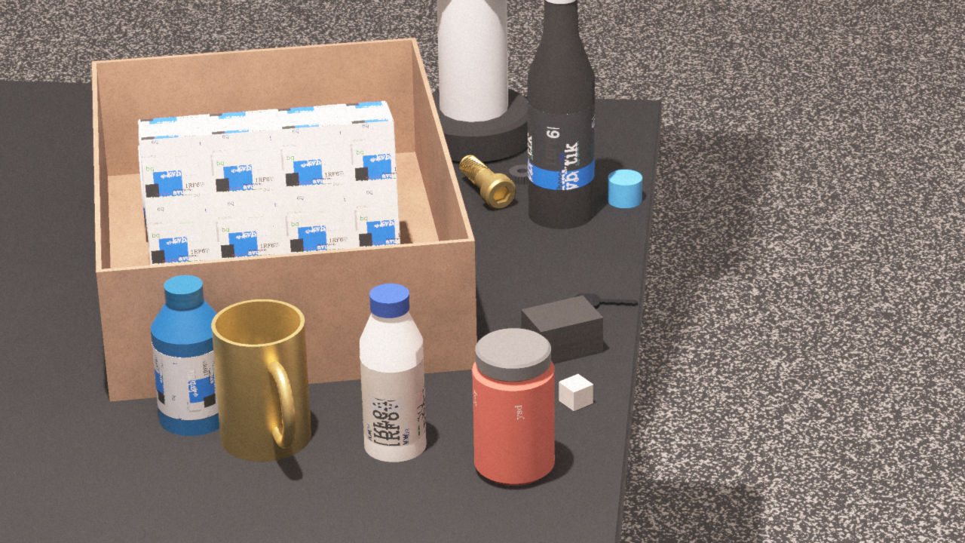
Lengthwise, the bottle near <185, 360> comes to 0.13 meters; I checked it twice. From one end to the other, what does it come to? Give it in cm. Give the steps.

True size ≈ 13.0 cm, as given
No estimate is needed, so the answer is 13.0 cm.
